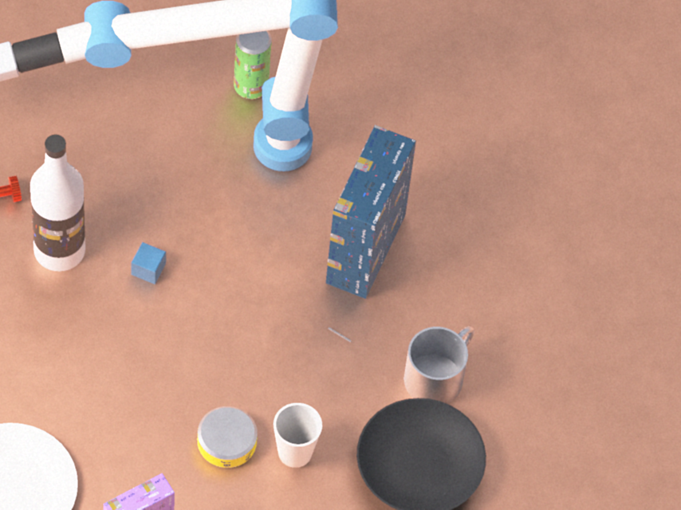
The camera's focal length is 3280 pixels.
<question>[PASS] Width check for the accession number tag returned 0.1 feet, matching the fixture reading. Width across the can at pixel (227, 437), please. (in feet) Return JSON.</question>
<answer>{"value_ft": 0.3}</answer>
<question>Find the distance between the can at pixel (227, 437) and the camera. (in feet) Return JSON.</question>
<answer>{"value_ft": 15.4}</answer>
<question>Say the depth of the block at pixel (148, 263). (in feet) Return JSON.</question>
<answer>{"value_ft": 15.8}</answer>
